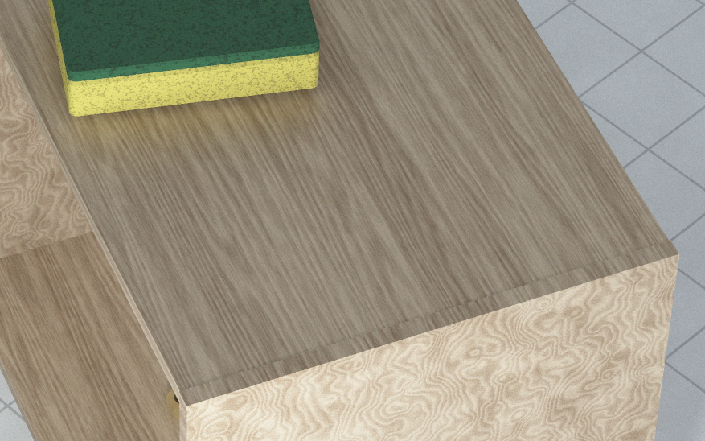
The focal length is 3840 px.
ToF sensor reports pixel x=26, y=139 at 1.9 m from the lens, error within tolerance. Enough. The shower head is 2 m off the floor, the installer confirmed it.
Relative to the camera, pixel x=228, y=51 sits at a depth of 1.66 m.
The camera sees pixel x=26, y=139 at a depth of 1.9 m.
